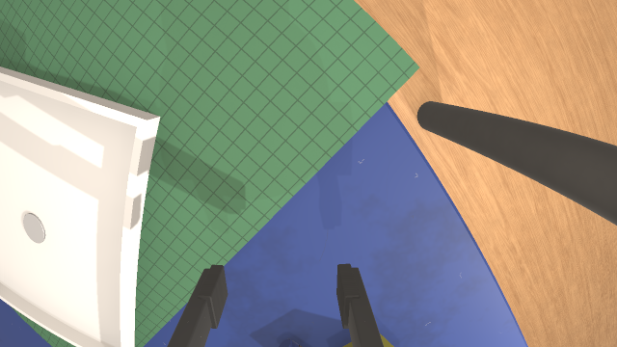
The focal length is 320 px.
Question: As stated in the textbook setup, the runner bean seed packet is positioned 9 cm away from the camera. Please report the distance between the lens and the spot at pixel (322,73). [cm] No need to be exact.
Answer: roughly 15 cm

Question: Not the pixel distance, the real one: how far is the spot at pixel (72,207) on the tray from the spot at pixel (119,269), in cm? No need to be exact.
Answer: roughly 5 cm

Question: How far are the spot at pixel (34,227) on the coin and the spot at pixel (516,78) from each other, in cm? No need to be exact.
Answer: roughly 118 cm

